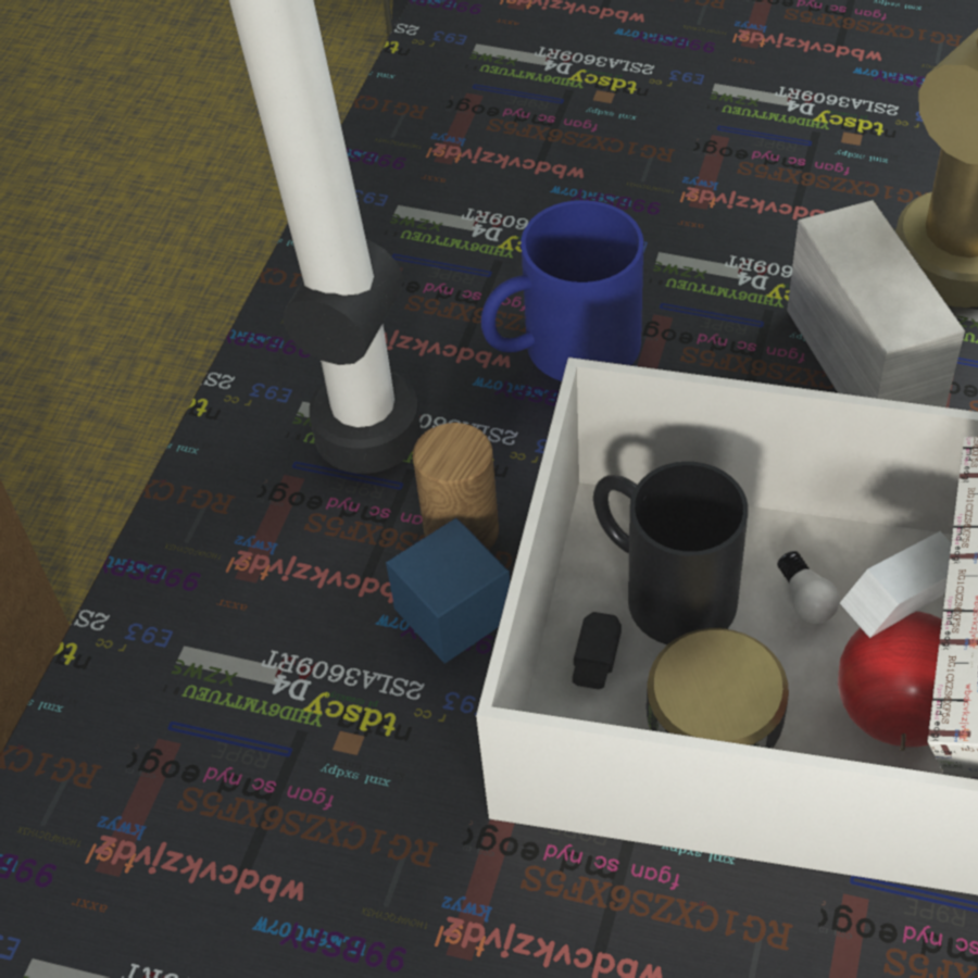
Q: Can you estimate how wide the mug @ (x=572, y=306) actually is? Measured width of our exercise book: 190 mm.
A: about 97 mm
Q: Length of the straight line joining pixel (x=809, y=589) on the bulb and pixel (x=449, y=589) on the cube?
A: about 224 mm
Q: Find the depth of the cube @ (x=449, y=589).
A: about 997 mm
